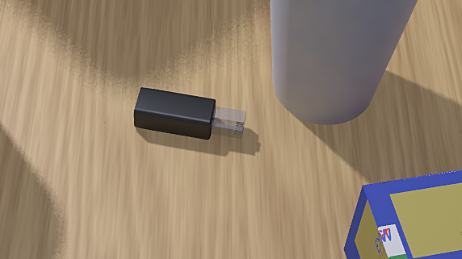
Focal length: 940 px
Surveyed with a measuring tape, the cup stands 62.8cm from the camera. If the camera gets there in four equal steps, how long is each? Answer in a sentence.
That would be 15.7cm.
